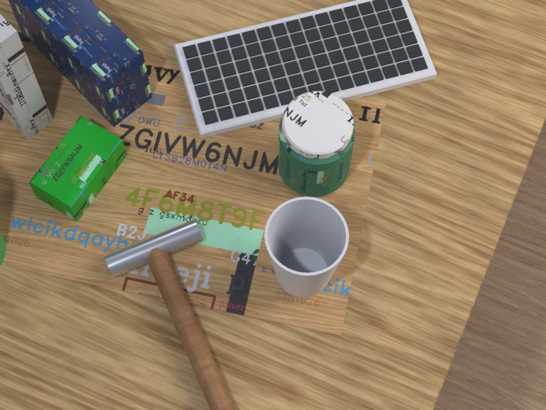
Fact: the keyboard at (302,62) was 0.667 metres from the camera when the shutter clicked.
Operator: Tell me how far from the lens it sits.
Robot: 0.667 metres.
